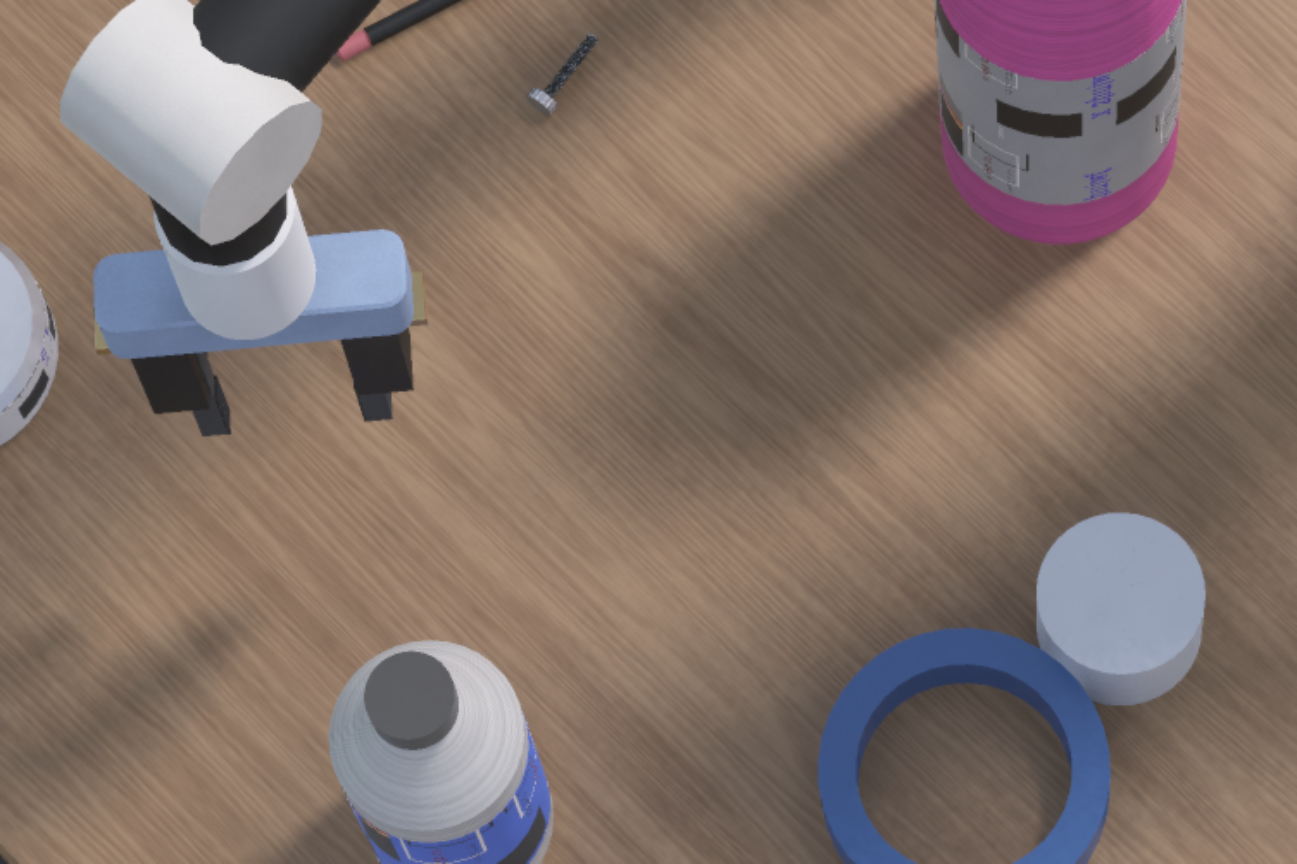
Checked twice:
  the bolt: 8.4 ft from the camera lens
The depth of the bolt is 8.4 ft.
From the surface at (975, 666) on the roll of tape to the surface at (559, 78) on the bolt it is 1.3 ft.
